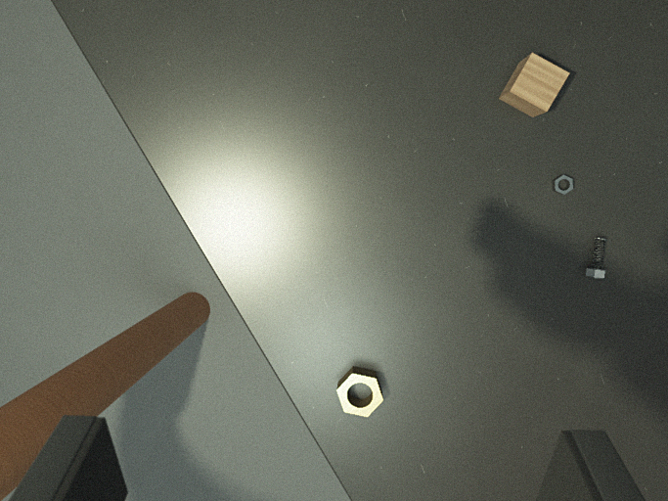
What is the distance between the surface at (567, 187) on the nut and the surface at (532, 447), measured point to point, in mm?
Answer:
210 millimeters.
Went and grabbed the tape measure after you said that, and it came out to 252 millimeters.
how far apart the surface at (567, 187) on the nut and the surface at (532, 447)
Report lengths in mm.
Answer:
252 millimeters.
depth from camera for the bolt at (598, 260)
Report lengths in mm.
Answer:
461 millimeters.
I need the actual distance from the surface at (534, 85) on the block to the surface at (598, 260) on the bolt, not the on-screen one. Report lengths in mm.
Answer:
167 millimeters.
